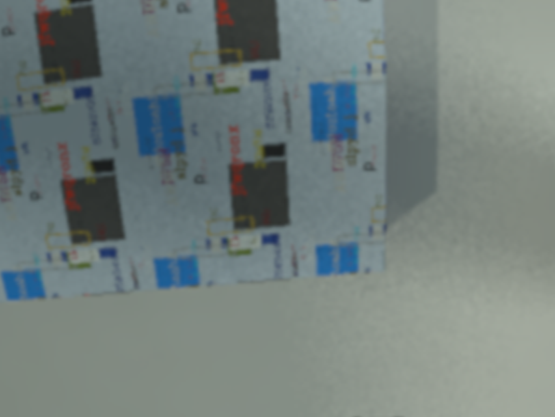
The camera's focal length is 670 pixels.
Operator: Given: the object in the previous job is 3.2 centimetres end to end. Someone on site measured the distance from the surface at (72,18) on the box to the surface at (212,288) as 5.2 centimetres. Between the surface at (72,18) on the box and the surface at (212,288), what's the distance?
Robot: 5.2 centimetres
